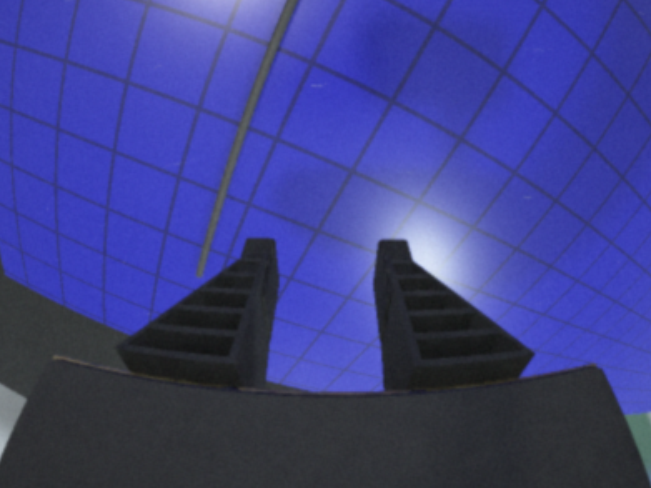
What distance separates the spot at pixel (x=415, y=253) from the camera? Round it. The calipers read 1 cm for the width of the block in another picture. 23 cm.
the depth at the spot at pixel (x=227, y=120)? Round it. 18 cm.
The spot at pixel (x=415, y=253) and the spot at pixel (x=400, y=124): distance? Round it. 9 cm.
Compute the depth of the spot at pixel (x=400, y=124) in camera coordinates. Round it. 18 cm.
